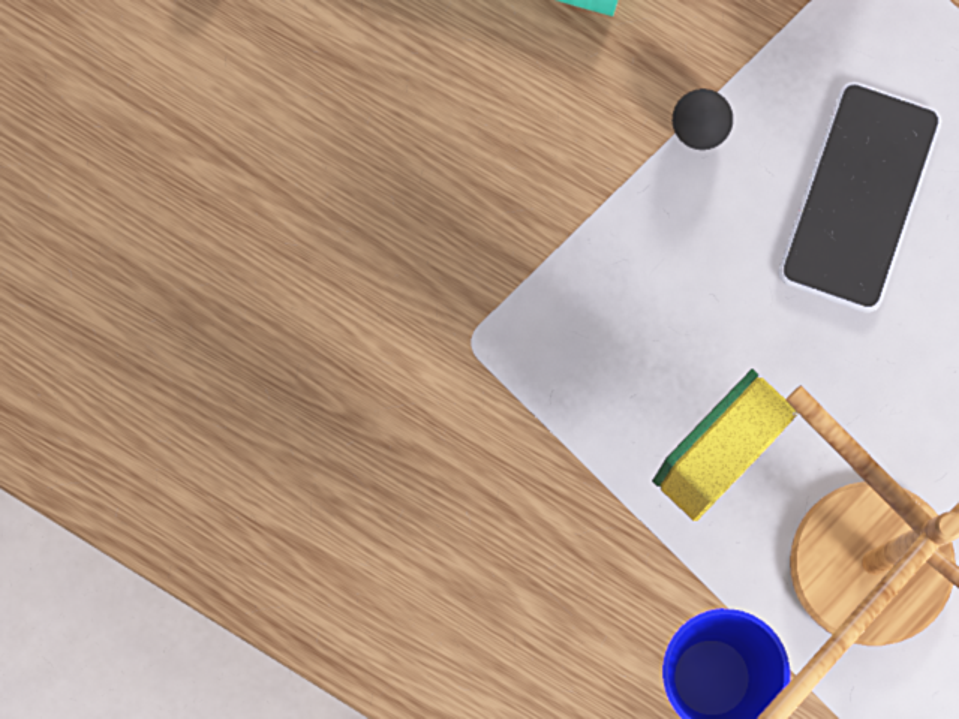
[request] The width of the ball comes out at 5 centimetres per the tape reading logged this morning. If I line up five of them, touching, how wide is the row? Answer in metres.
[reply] It works out to 0.25 m.
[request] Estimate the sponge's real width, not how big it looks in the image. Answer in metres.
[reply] 0.05 m
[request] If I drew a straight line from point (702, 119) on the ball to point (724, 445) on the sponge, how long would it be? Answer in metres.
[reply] 0.35 m
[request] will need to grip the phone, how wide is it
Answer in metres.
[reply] 0.09 m wide.
